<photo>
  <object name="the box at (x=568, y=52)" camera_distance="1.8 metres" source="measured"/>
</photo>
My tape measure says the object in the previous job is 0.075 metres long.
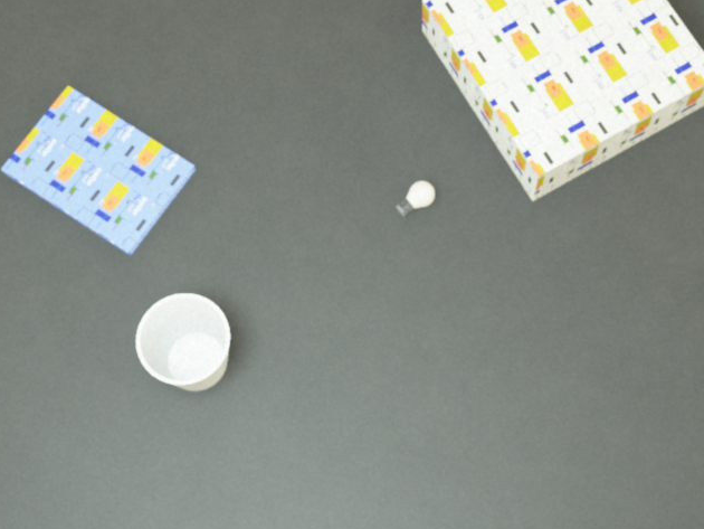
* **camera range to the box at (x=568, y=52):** 1.8 metres
